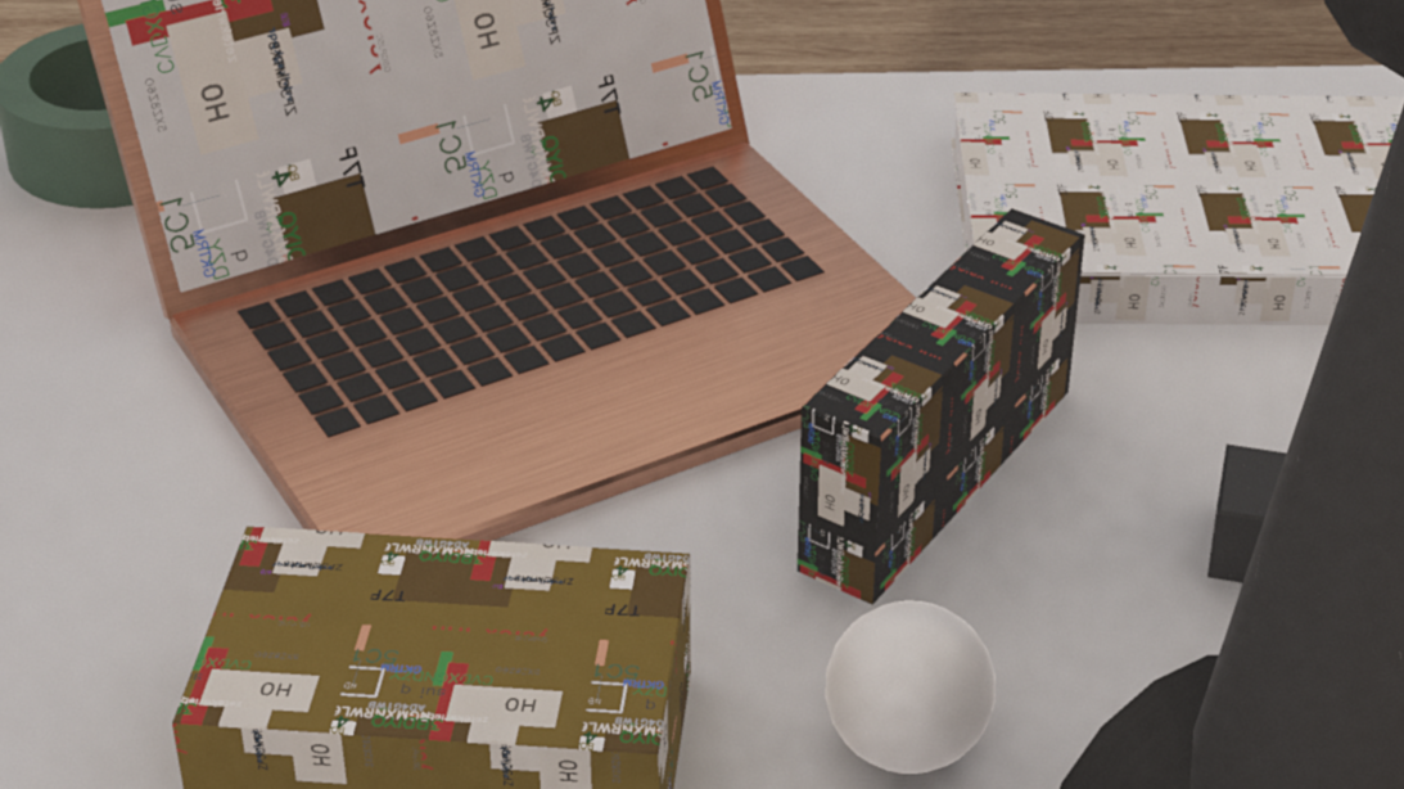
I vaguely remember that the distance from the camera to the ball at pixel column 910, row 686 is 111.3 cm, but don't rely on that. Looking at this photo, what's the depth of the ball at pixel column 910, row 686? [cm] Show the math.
Physical size ≈ 6.5 cm
Endpoints: (826, 687), (994, 687)
Size in pixels = 994 - 826 = 168 px
Focal length ≈ 2520 px
Distance from the camera = focal length * physical size / size in pixels = 2520 * 6.5 / 168 = 97.5 cm
